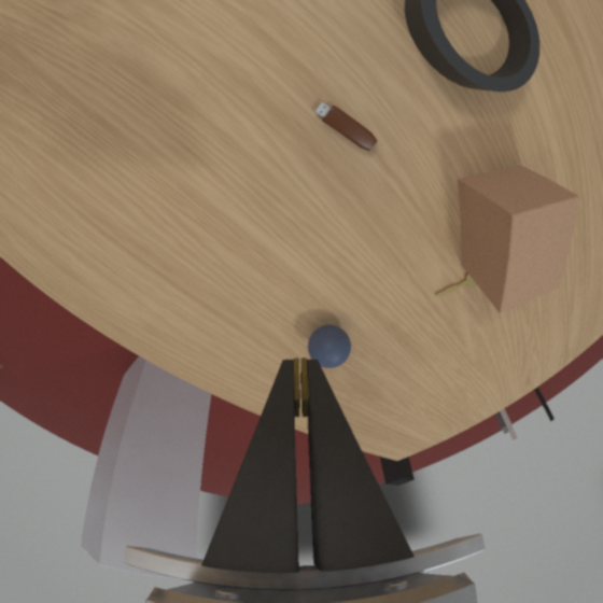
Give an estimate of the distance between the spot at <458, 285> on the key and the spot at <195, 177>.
Around 24.1 cm
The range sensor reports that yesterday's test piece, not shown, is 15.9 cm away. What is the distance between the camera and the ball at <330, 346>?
Around 23.4 cm
